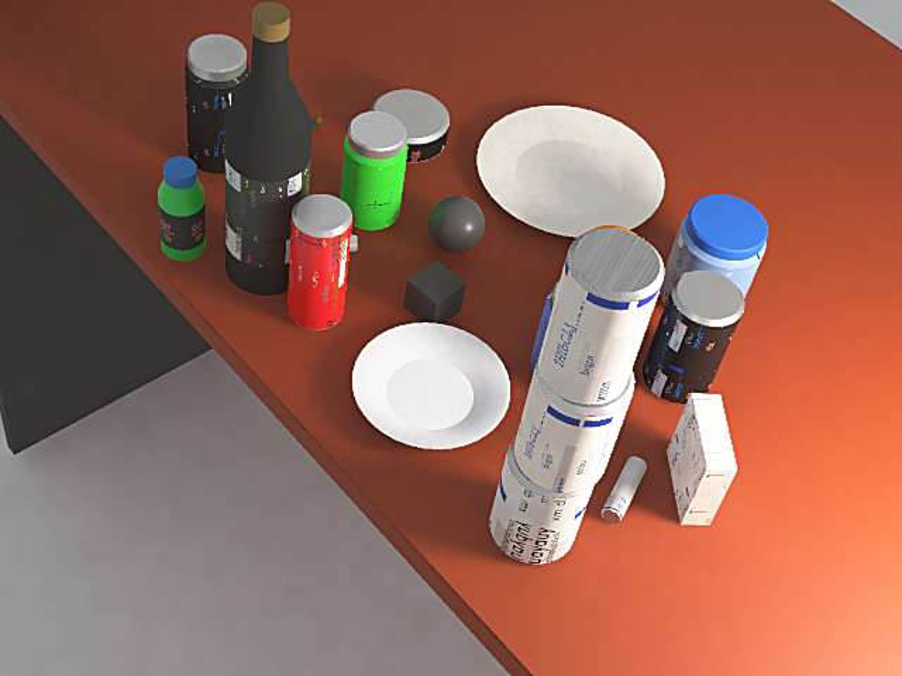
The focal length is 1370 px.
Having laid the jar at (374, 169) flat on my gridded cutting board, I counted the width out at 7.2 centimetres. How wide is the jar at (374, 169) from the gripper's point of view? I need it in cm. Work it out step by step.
Actual size: about 7.2 cm (from the question)
No estimate is needed, so the answer is 7.2 cm.
